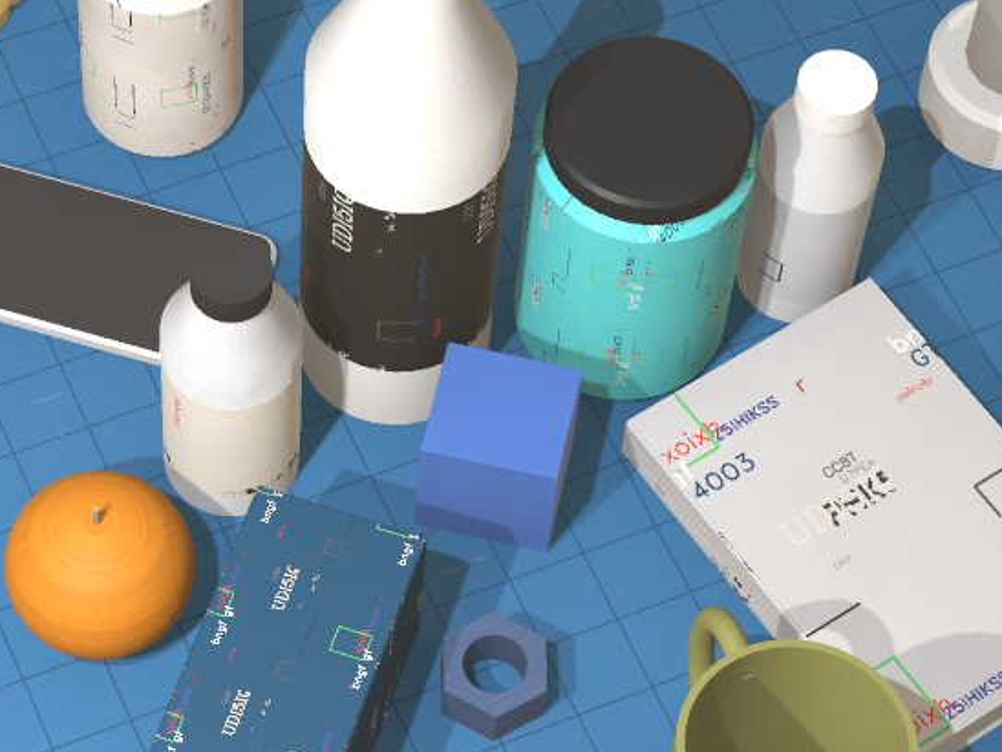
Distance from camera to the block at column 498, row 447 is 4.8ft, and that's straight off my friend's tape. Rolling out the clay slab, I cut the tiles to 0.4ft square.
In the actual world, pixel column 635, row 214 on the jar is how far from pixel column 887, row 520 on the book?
0.5ft
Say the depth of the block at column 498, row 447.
4.8ft
